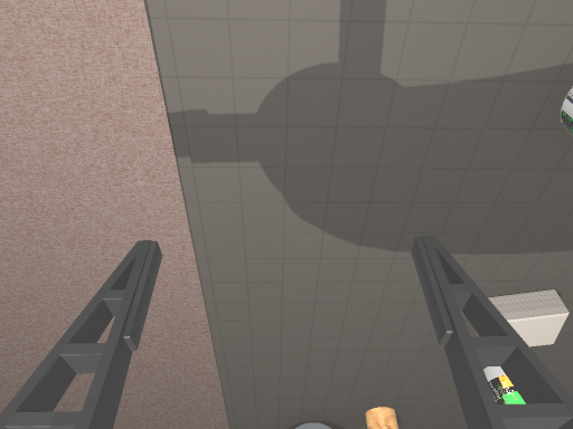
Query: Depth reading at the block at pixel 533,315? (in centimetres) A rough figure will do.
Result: 35
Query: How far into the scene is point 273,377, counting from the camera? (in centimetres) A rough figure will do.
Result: 48
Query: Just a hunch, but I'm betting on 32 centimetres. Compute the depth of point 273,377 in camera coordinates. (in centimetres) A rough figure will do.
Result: 48
